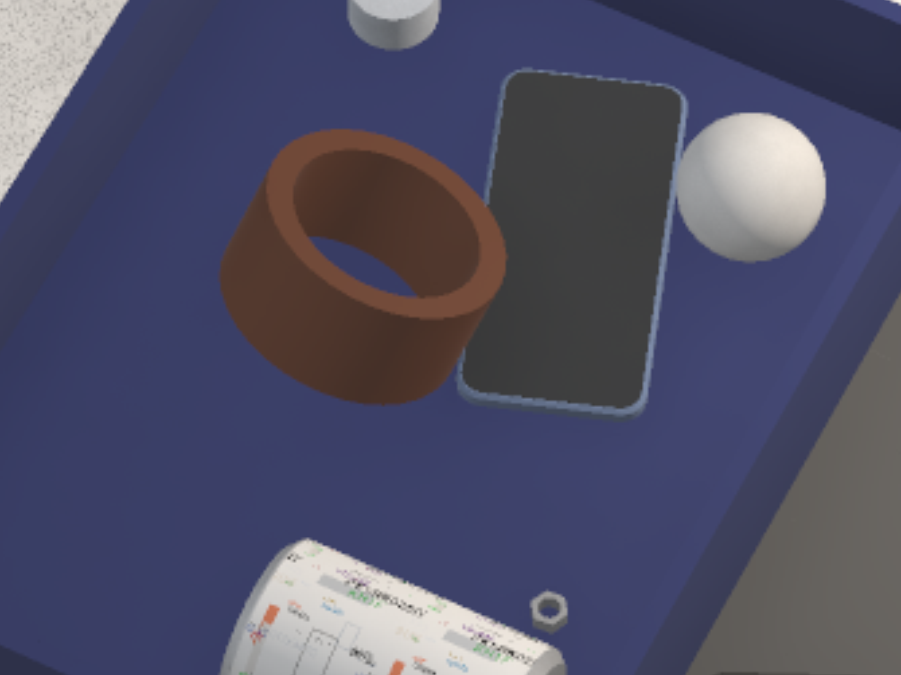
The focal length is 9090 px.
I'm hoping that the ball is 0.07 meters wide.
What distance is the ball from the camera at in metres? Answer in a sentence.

That's 3.42 meters.

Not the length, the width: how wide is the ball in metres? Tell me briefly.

Around 0.06 meters across.

